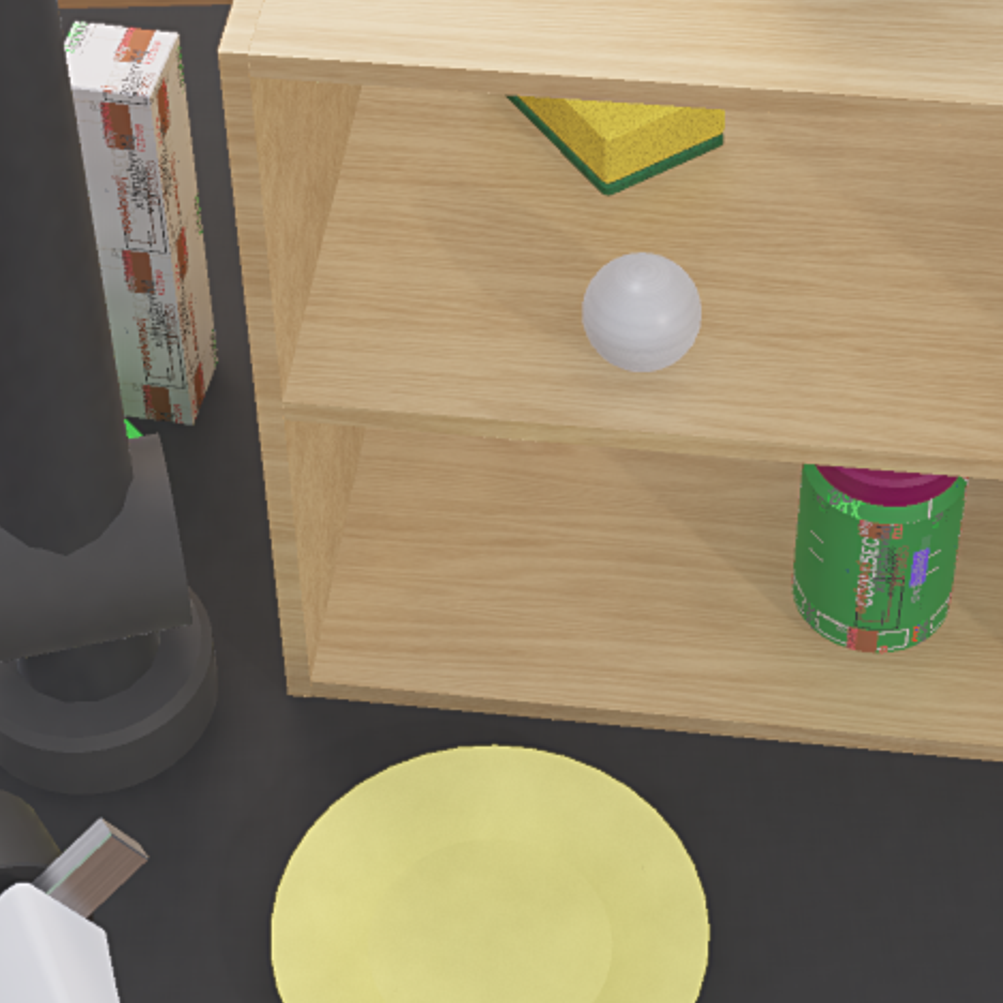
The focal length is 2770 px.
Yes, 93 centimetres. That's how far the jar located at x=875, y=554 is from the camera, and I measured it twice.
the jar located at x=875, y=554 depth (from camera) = 93 centimetres
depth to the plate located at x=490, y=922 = 90 centimetres
